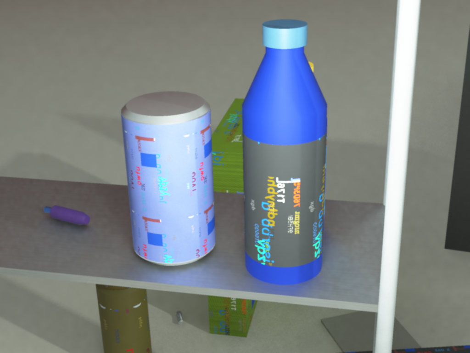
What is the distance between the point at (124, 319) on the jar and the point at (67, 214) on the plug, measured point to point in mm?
295 mm
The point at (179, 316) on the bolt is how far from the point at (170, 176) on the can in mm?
537 mm
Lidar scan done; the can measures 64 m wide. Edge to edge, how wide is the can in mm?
64 m can't be right. It looks like about 64 mm.
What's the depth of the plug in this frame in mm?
608 mm
